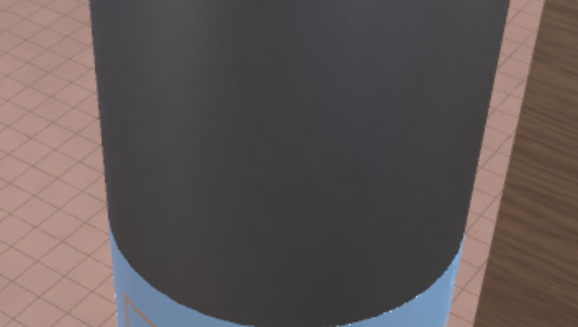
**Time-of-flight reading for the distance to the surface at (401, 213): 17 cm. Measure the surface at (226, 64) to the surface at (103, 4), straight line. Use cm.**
roughly 2.3 centimeters

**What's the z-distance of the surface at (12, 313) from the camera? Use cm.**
roughly 123.9 centimeters

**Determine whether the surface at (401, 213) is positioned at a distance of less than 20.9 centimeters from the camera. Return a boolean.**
true

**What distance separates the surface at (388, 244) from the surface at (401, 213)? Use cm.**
roughly 0.6 centimeters

